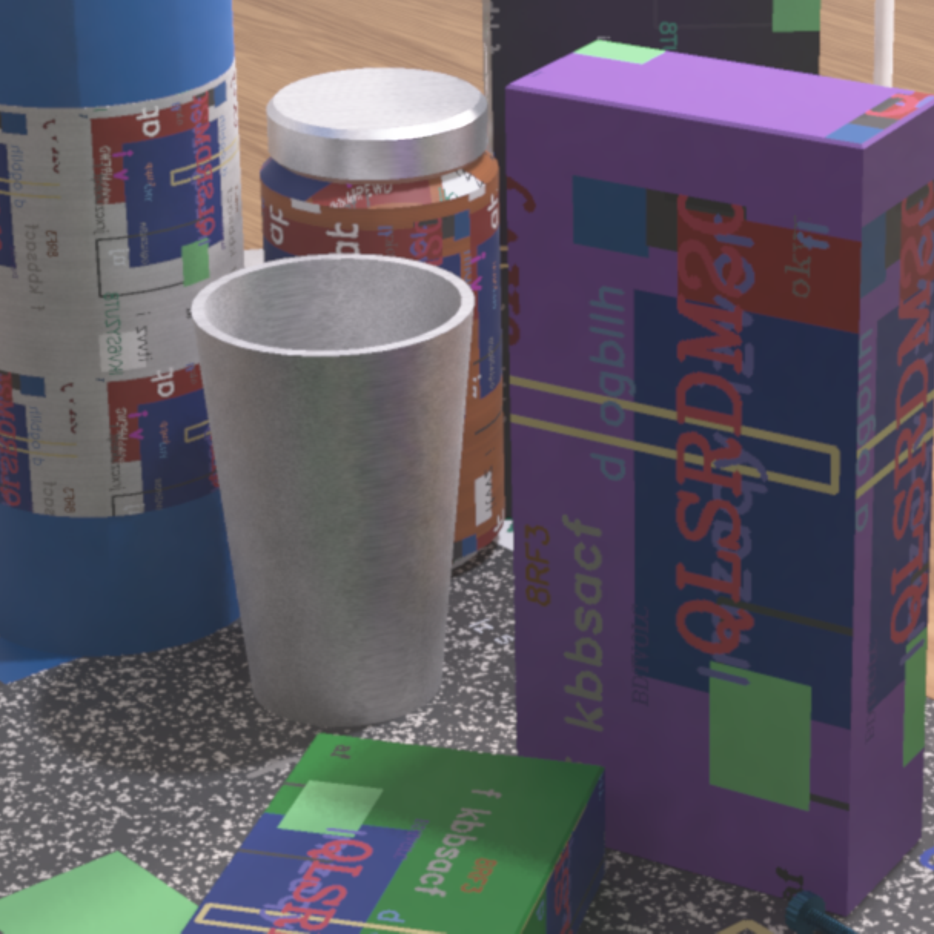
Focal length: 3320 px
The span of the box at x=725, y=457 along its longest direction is 19 cm.
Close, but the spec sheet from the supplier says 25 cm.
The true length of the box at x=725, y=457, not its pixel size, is 25 cm.
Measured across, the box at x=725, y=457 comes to 13 cm.
